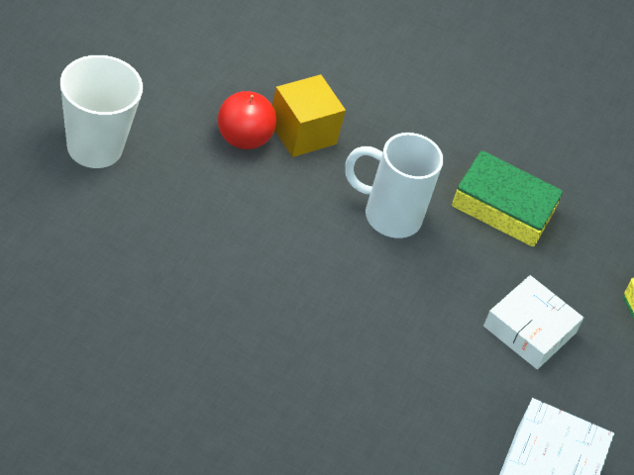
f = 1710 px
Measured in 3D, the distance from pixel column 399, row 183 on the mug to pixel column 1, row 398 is 0.48 m.
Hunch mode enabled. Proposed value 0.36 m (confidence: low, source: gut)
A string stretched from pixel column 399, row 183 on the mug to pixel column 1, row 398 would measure 0.48 m.
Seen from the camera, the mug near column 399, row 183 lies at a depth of 1.86 m.
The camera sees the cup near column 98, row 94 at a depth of 1.92 m.
